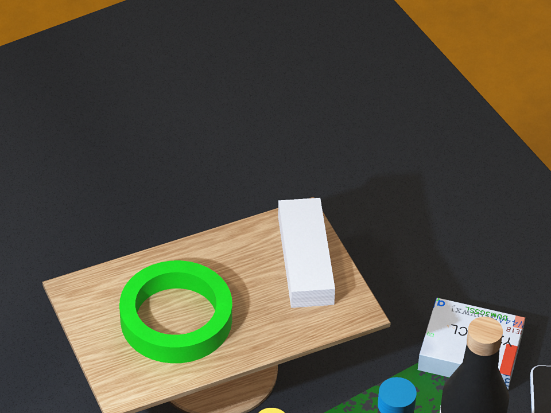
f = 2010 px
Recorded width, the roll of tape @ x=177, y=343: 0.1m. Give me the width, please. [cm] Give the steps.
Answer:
Actual span = 10.0 cm (from the question)
Answer: 10.0 cm
